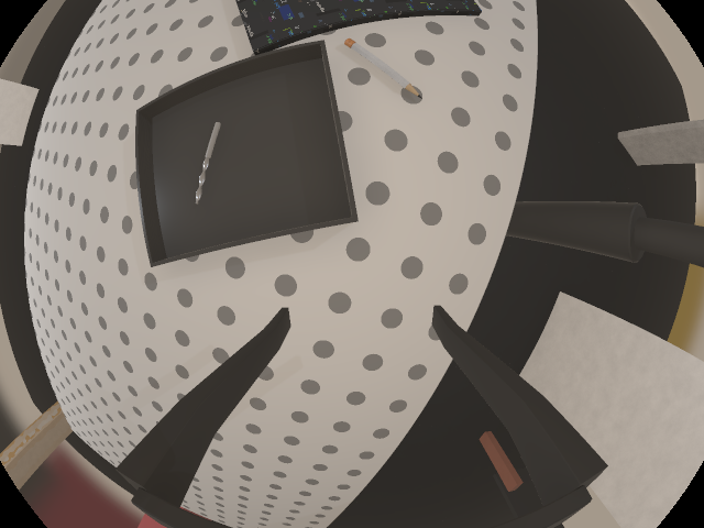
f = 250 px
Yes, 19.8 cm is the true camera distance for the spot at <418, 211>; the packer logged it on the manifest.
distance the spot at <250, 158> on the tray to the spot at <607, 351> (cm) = 125.1
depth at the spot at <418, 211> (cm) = 19.8
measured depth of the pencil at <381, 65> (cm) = 16.5
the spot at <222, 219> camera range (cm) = 19
